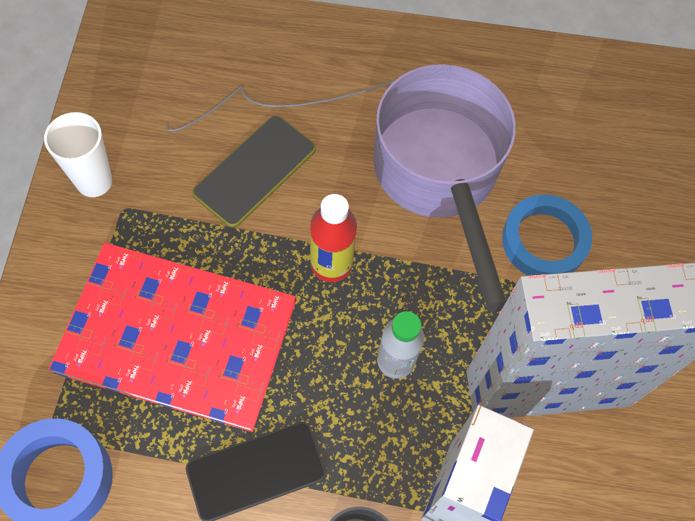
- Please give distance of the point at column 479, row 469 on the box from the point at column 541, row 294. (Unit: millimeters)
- 178 mm.
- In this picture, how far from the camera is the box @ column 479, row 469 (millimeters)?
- 807 mm.
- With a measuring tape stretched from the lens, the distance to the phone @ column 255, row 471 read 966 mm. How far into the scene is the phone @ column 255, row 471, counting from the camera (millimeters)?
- 966 mm.
